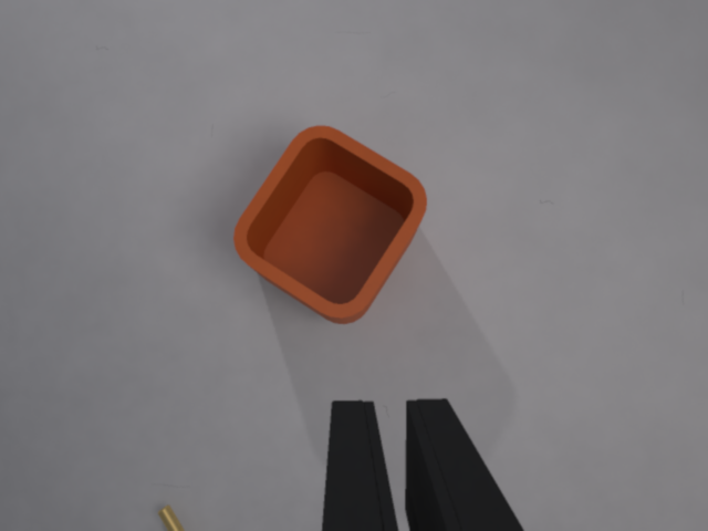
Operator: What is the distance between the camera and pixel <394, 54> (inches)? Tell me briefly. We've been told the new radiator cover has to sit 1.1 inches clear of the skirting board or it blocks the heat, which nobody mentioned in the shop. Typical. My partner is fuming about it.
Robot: Approximately 17.8 inches.
